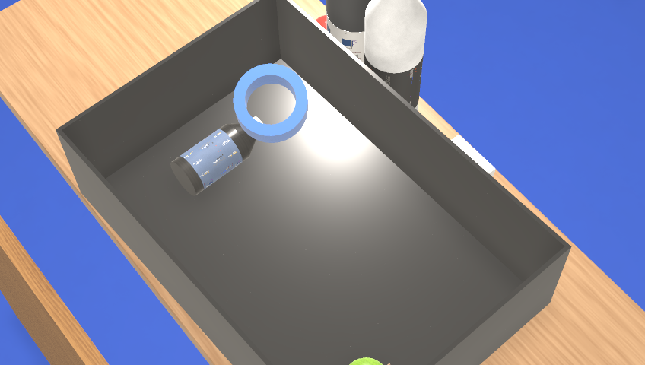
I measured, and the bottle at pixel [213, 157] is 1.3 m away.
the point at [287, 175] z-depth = 1.34 m
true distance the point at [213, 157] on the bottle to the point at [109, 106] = 0.14 m
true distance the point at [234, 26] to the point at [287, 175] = 0.2 m
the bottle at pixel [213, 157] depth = 1.3 m
